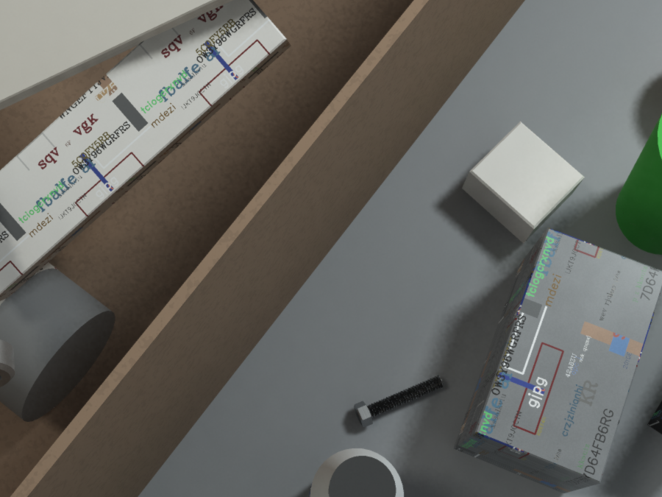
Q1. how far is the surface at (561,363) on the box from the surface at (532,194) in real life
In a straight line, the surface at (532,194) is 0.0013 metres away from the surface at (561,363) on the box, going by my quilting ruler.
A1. Roughly 0.118 metres. The 0.0013 metres figure must have the wrong number or unit.

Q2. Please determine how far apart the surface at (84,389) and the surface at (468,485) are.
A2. Around 0.229 metres.

